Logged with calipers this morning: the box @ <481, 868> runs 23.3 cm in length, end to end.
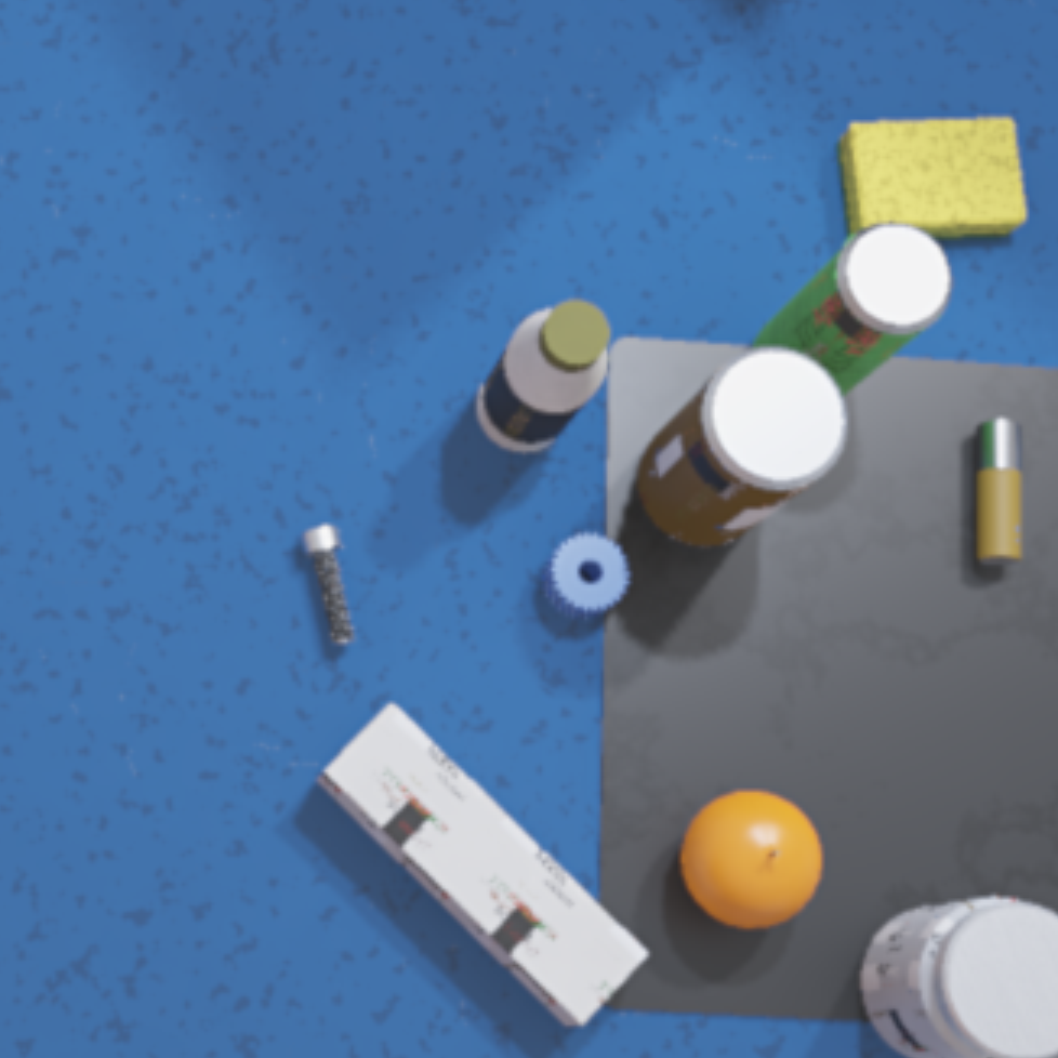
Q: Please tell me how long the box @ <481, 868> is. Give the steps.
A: True span = 23.3 cm (as stated)
No estimate is needed, so the answer is 23.3 cm.
